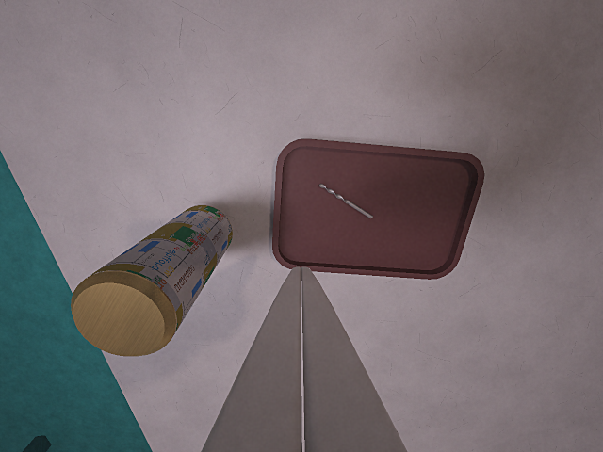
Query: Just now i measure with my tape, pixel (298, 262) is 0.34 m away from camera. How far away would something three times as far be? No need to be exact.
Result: 1.02 m
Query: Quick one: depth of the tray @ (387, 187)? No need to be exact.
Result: 0.31 m
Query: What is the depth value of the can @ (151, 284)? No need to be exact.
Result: 0.17 m
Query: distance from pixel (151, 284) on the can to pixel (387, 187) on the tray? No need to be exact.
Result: 0.26 m
